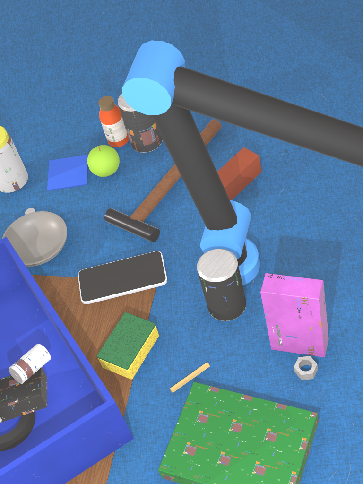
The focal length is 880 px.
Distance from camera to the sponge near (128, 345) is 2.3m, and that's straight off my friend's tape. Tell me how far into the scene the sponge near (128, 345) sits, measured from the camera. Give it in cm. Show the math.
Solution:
Distance = 230.0 cm, as given
So the depth is 230.0 cm.
